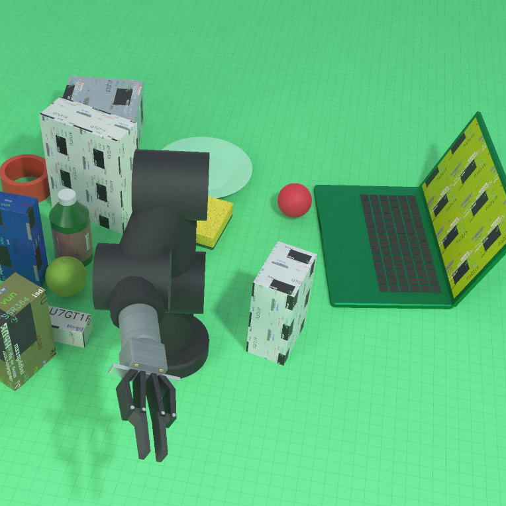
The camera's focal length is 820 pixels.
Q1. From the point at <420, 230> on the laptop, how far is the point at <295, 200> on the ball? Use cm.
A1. 25 cm

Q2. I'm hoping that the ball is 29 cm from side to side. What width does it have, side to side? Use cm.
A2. 6 cm wide.

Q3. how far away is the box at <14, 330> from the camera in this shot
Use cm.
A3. The depth is 121 cm.

